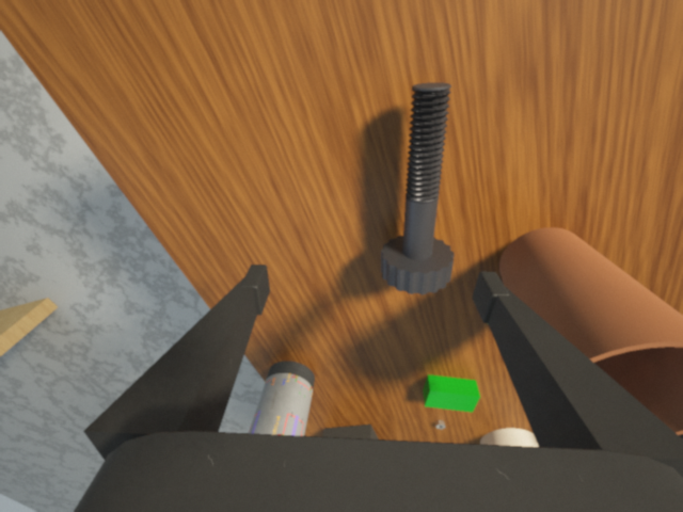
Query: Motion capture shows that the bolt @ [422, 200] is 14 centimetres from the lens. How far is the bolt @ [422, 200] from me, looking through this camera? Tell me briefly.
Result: The answer is 14 centimetres.
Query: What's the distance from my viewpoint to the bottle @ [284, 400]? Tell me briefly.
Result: Depth: 22 centimetres.
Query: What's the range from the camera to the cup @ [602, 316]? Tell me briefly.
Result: The depth is 11 centimetres.
